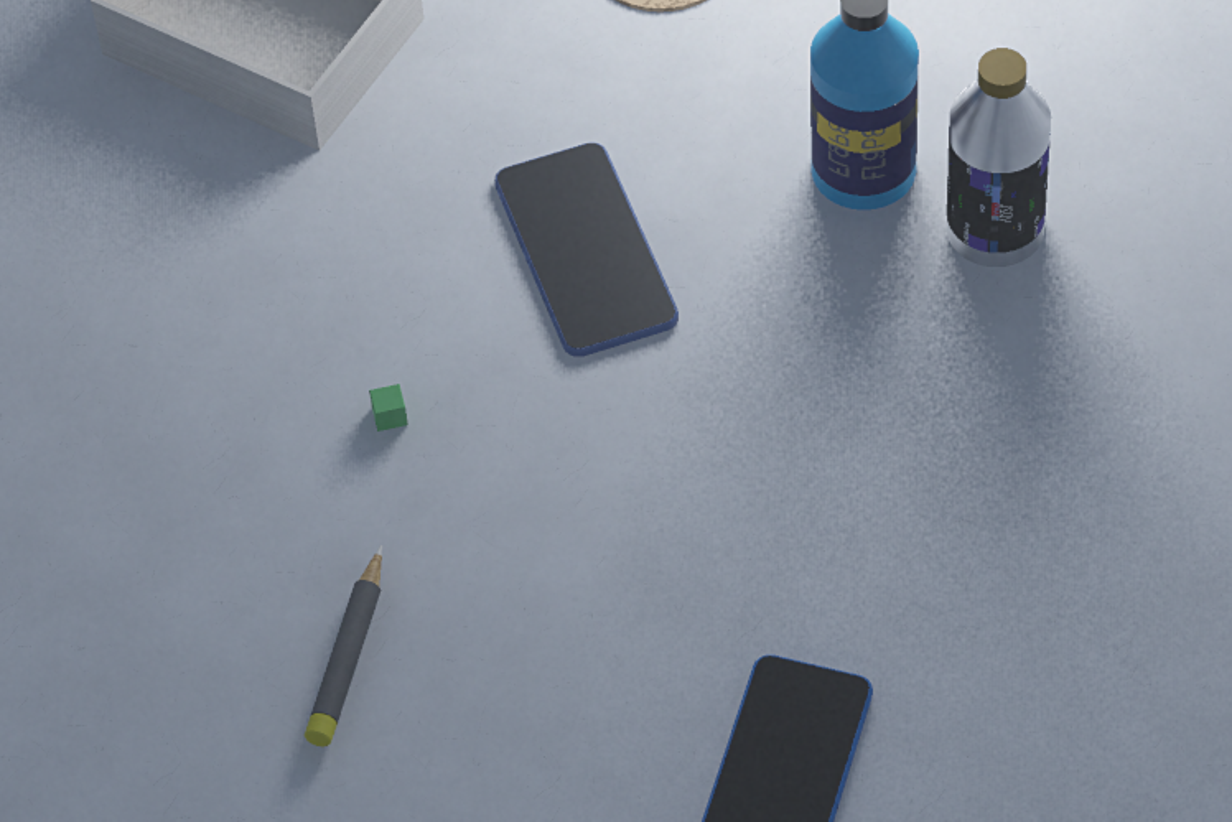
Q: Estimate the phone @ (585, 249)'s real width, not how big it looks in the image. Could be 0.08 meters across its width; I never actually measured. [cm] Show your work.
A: Distance from the camera ≈ 263.3 cm
Opposite edges: (532, 271), (640, 226)
Span in pixels = √((640 − 532)² + (271 − 226)²) = 117 px
Focal length ≈ 4120 px
True span = distance from the camera × span in pixels ÷ focal length = 263.3 × 117 ÷ 4120 = 7.5 cm
